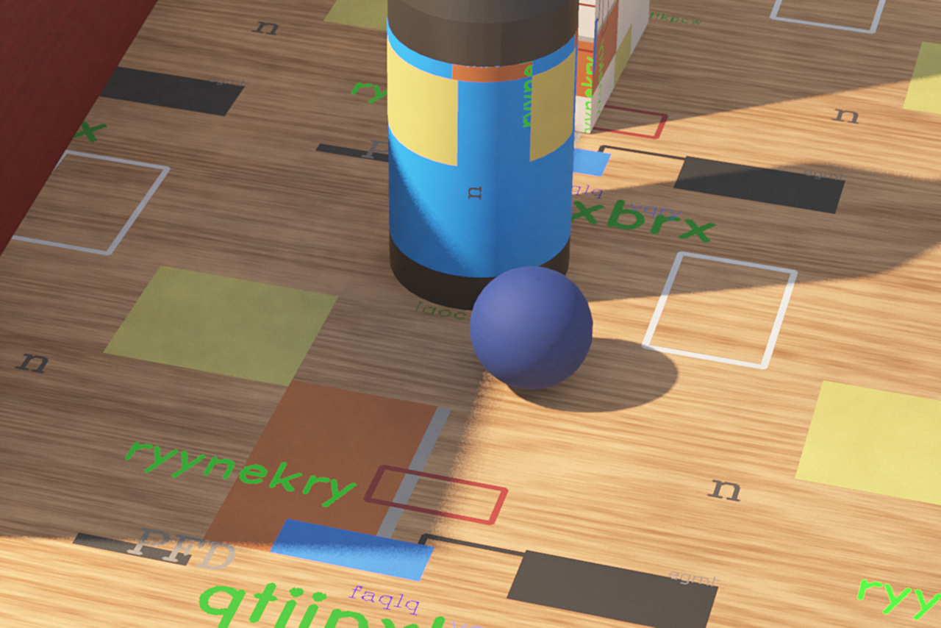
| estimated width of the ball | 4 centimetres |
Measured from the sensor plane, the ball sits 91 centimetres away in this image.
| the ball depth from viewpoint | 91 centimetres |
